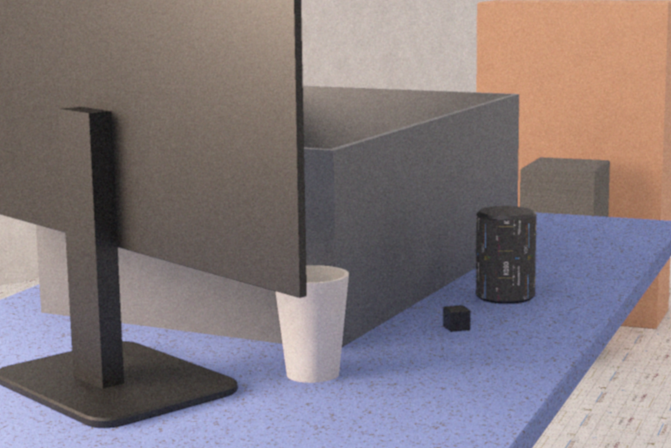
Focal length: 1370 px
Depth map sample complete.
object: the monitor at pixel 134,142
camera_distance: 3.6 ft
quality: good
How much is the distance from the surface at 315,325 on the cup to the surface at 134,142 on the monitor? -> 0.7 ft
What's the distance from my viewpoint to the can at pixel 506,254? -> 4.6 ft
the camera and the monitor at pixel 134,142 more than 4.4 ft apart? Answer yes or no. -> no
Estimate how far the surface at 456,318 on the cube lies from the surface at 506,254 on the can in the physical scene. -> 0.4 ft
